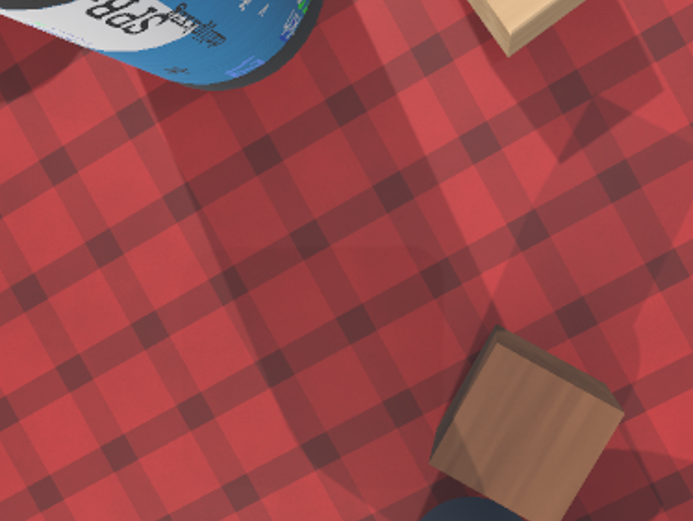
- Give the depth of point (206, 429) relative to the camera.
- I'd say 27.2 cm.
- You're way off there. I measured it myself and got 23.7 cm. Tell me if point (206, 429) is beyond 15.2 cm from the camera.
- Yep
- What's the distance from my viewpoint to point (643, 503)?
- Depth: 21.9 cm.
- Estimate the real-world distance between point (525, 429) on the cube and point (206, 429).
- It comes to 9.1 cm.
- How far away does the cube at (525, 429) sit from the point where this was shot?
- It's 19.1 cm away.
